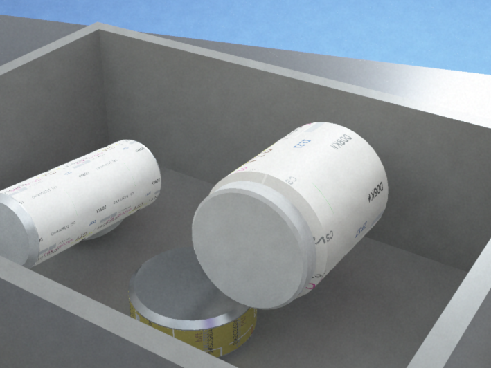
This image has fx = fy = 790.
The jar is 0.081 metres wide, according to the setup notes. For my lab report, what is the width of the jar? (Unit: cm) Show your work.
Physical size = 8.1 cm (given)
There's nothing to calculate: the width is 8.1 cm.
